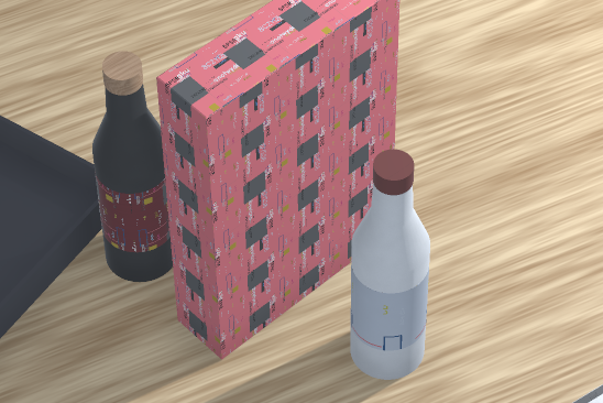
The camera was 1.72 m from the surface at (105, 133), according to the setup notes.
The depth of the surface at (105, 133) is 1.72 m.
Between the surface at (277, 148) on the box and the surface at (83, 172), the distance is 0.29 m.
